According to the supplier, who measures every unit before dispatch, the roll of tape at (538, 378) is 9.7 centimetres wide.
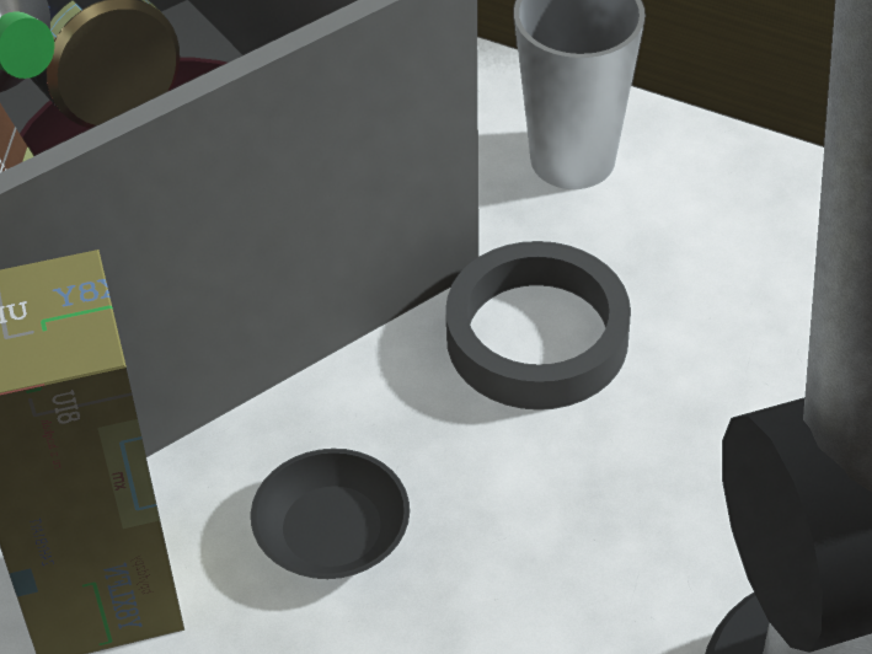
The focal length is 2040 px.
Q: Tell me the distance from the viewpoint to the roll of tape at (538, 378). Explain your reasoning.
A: Actual size = 9.7 cm (from the question)
Opposite edges: (447, 325), (629, 325)
Apparent size = 629 - 447 = 182 px
Depth = focal length * actual size / apparent size = 2040 * 9.7 / 182 = 108.7 cm
